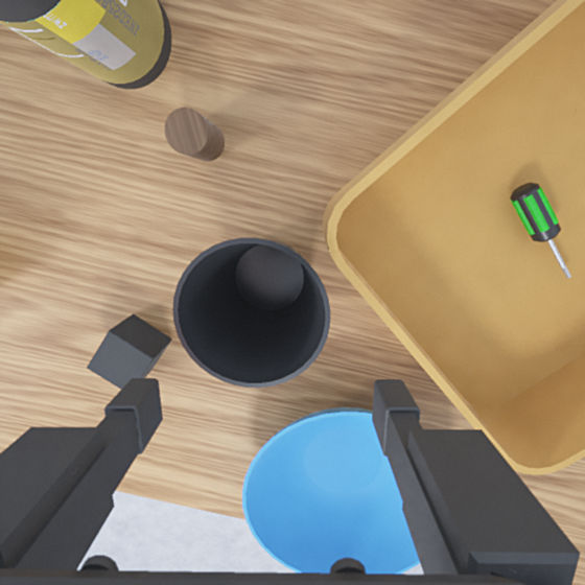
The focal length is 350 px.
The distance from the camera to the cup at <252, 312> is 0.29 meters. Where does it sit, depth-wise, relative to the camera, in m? 0.29 meters
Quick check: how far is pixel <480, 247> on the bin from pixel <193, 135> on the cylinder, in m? 0.229 meters
